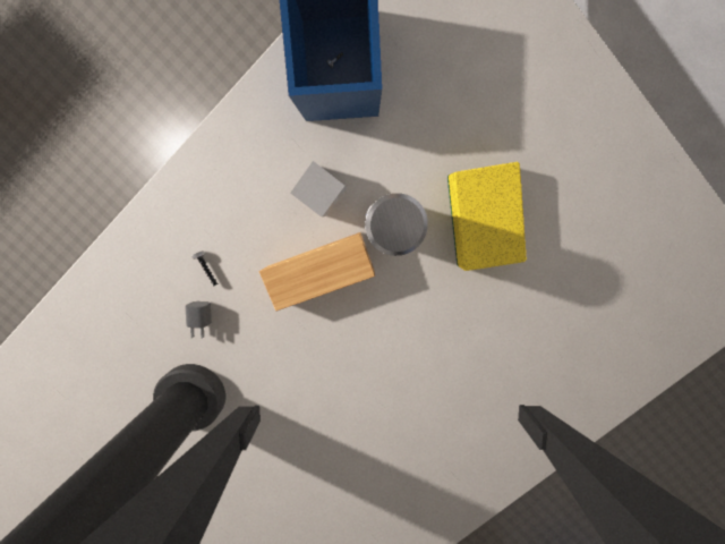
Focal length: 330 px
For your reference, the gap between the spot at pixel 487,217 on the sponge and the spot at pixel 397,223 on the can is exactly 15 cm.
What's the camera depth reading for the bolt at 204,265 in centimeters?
40.8 centimetres.
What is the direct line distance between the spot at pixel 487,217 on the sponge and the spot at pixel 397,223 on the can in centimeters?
It comes to 15 centimetres.
